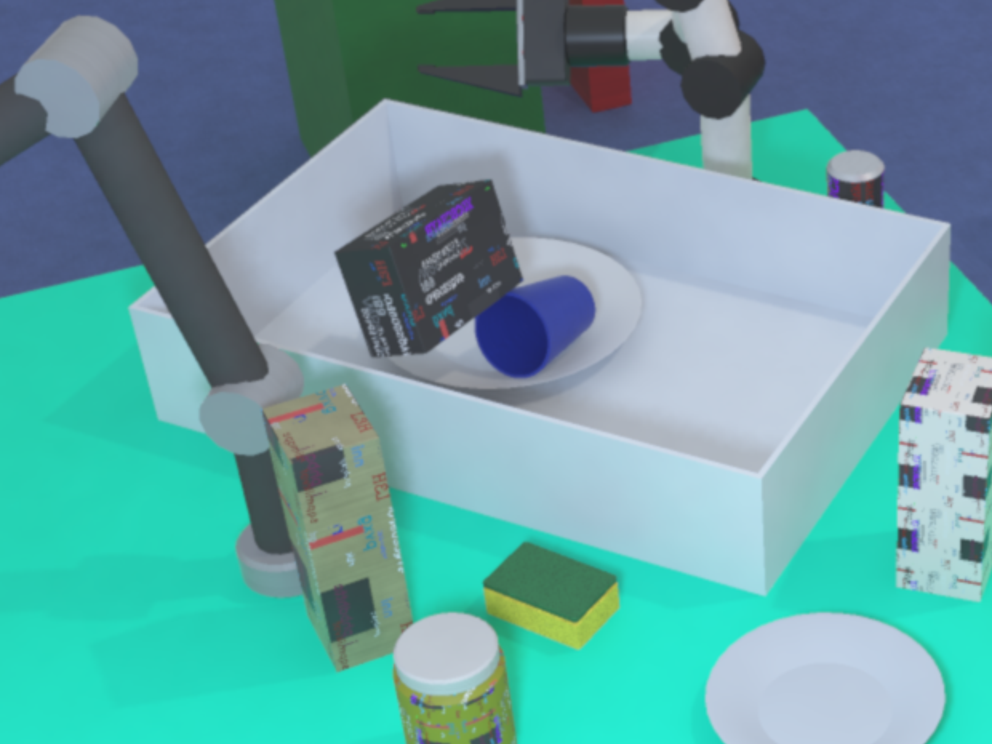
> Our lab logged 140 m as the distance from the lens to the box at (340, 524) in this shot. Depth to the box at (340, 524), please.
I think there's been a mix-up: it looks like 1.54 m, not 140 m.
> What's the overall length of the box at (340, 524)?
0.22 m.
